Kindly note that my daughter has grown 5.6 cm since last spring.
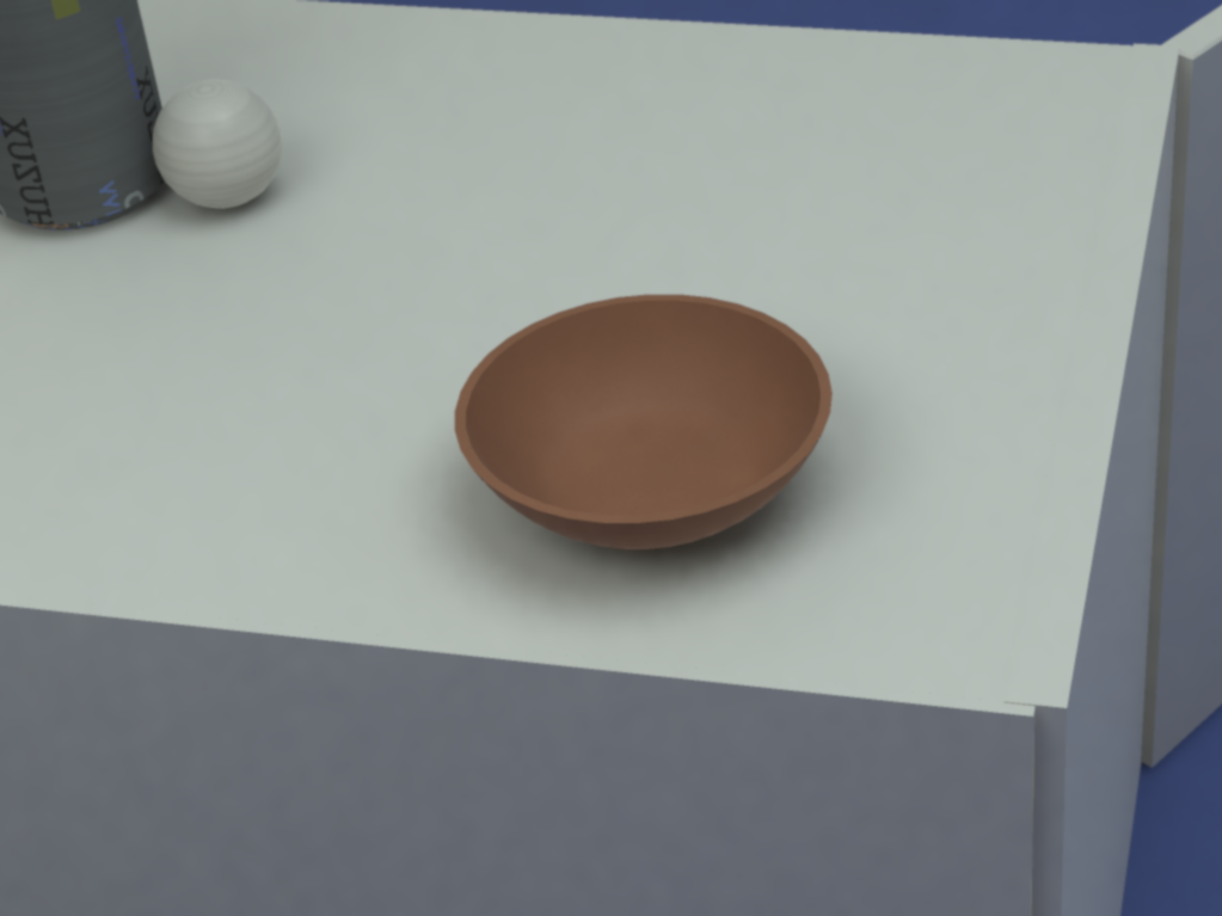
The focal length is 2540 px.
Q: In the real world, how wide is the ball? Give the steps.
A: Distance ≈ 78.3 cm
Edges: (153, 143), (281, 143)
Size in pixels = 281 - 153 = 128 px
Physical size = distance · size in pixels / focal length = 78.3 · 128 / 2540 = 3.9 cm
